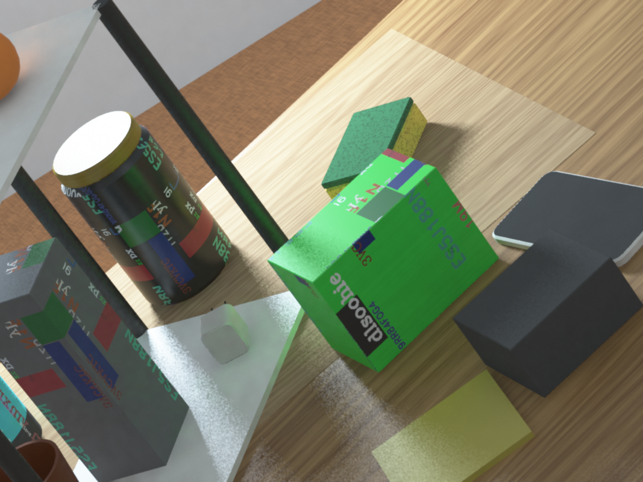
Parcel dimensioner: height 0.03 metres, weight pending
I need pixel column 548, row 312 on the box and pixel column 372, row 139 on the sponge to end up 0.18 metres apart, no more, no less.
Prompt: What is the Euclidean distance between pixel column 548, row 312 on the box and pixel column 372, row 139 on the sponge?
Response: 0.42 metres

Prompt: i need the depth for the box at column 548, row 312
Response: 2.41 metres

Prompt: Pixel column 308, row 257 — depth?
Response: 2.56 metres

